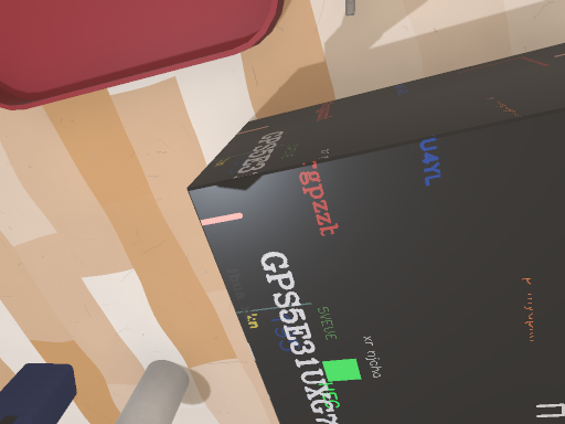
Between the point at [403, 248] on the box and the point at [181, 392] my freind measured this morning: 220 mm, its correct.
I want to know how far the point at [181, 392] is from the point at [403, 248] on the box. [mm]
220 mm
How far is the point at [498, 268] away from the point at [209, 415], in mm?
260 mm
